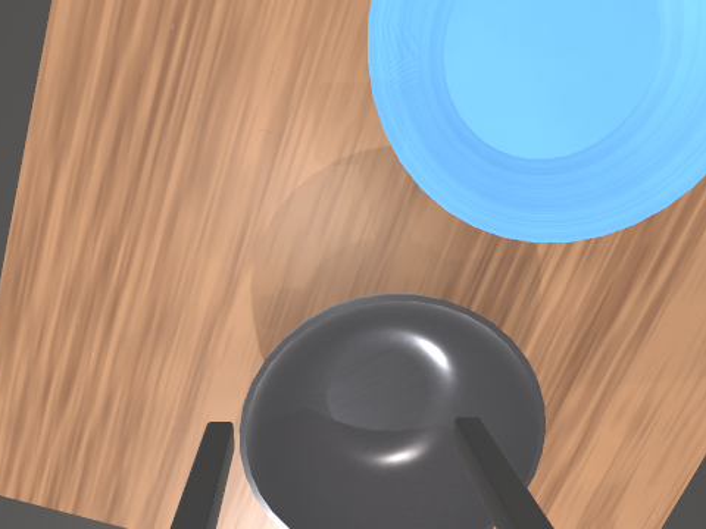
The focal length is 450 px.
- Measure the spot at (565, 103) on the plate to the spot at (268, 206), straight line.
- 15.5 cm
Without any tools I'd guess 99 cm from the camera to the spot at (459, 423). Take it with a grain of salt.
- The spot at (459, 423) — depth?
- 12.5 cm
